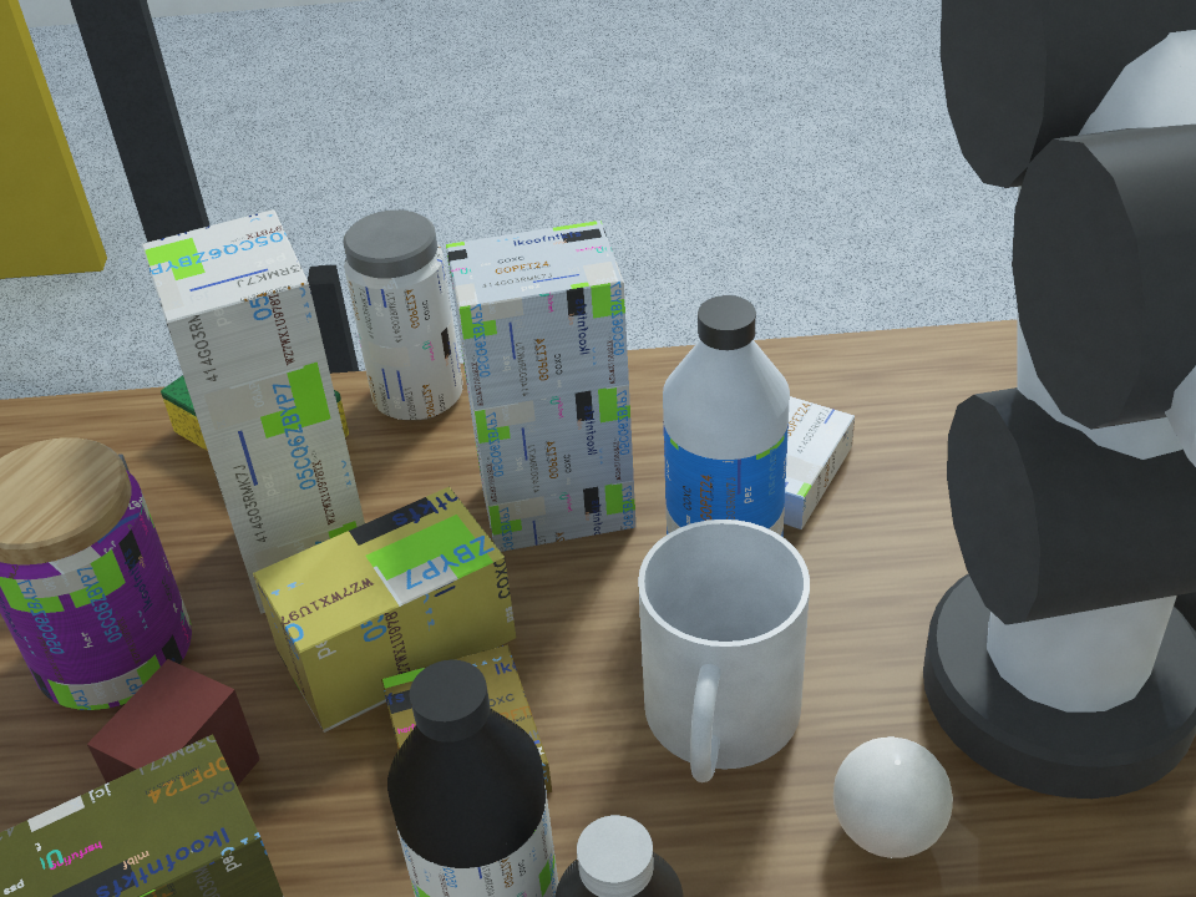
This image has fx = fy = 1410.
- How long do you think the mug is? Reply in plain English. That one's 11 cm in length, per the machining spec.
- 11 cm, going by the figure you gave.
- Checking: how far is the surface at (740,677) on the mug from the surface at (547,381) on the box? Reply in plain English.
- Straight line: 17 cm.
